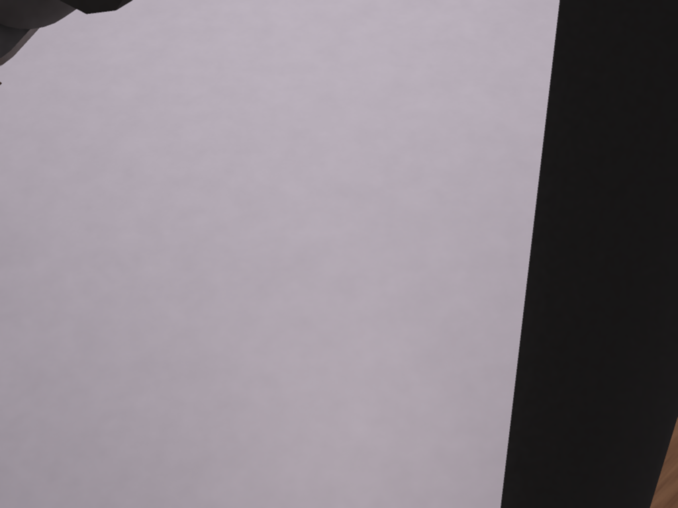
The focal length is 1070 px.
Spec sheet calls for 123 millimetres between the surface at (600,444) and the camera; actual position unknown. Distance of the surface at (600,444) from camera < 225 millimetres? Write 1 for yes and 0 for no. 0
